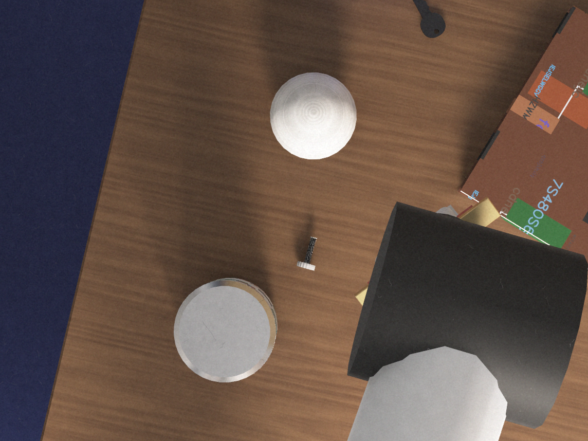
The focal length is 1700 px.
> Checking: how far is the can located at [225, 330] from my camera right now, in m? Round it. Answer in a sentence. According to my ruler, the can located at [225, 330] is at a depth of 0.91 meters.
It's 0.91 meters away.
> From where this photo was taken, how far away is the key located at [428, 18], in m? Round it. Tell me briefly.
0.99 meters.
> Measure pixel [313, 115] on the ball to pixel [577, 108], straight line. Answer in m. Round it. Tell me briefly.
Straight line: 0.15 meters.
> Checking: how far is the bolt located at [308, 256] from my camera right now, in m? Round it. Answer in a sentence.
That's 0.99 meters.
